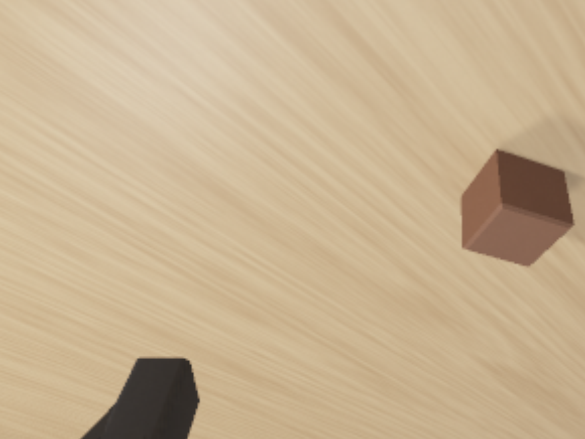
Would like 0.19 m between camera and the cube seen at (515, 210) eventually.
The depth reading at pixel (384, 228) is 0.23 m.
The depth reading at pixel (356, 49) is 0.17 m.
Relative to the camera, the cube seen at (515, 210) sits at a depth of 0.17 m.
